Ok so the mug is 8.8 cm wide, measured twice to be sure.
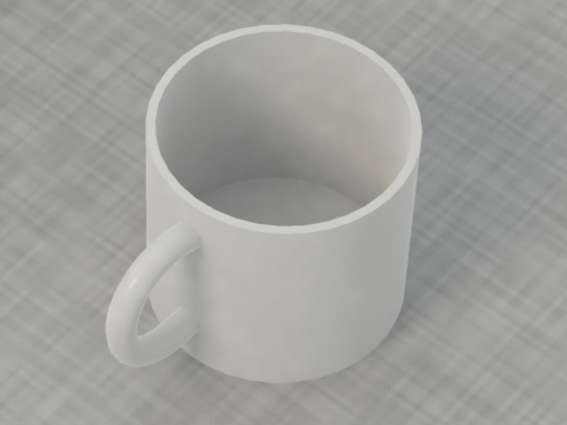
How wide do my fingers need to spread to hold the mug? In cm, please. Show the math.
Real size ≈ 8.8 cm (given)
No estimate is needed, so the answer is 8.8 cm.
